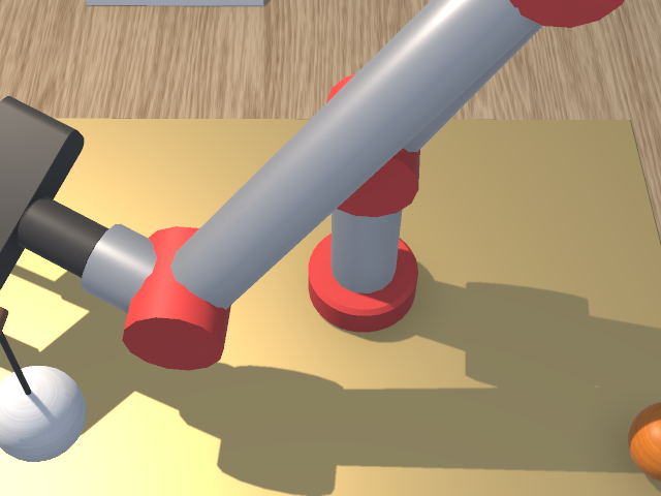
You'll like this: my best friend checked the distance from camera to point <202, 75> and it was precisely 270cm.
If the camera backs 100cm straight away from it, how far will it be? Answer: It works out to 370cm.
